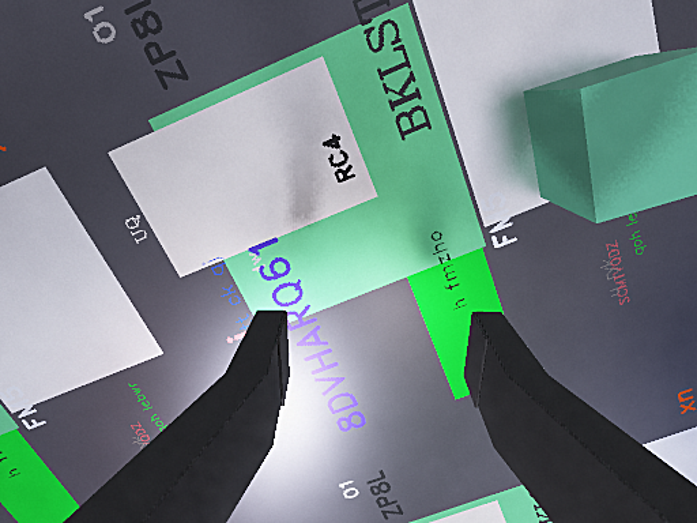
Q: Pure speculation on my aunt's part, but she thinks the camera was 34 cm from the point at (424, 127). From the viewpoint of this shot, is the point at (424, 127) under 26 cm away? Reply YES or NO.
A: YES
